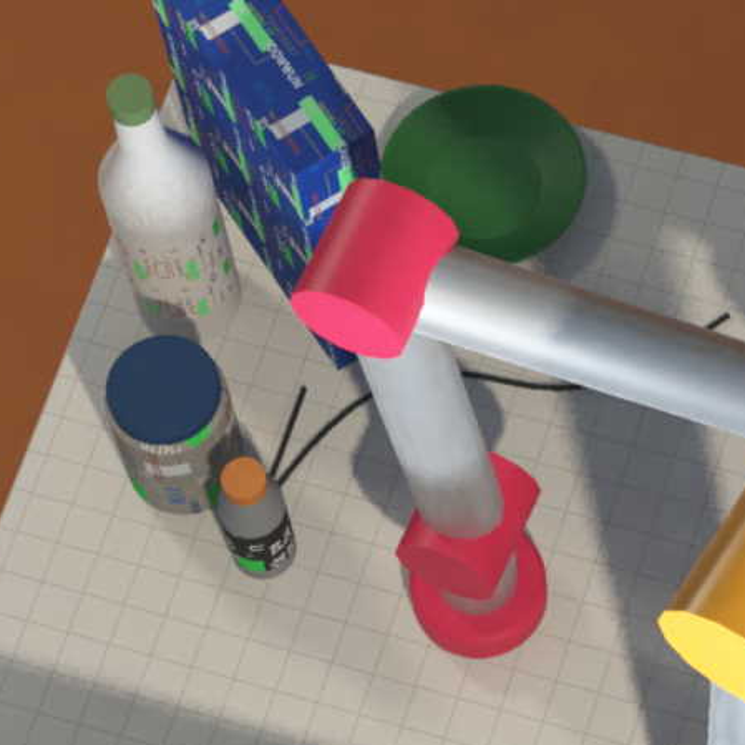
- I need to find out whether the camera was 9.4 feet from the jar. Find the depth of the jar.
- Looks like 8.2 feet.
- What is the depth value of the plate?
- Roughly 8.9 feet.
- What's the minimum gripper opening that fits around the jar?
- roughly 0.3 feet
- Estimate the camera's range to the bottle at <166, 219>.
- Approximately 8.2 feet.
